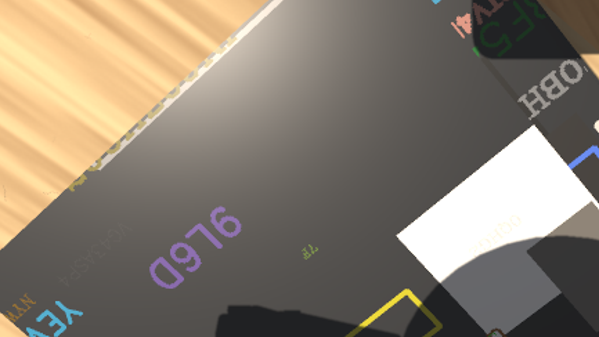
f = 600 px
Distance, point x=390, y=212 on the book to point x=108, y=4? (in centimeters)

approx 9.8 cm

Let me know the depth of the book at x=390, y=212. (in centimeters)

It's roughly 16.6 cm from the lens.

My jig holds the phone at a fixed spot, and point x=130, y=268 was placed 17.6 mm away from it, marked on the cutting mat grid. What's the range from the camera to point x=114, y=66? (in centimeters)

Estimated at 17.6 cm.

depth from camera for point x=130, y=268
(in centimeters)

I think there's been a mix-up: it looks like 17.6 cm, not 17.6 mm.

